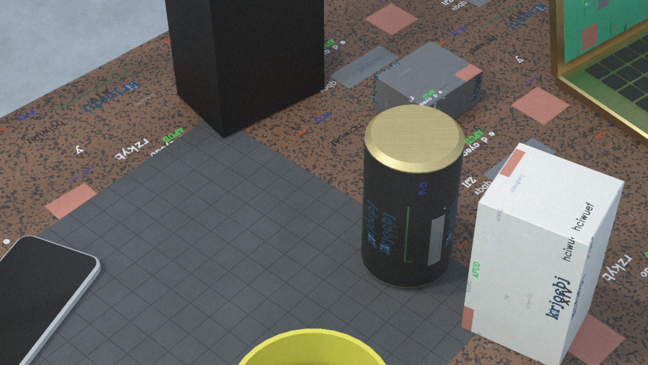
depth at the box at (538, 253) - 25 inches
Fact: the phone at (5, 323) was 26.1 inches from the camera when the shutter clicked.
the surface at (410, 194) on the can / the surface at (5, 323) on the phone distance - 10.5 inches
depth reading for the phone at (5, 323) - 26.1 inches
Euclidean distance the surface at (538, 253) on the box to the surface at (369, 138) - 4.8 inches
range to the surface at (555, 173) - 23.7 inches
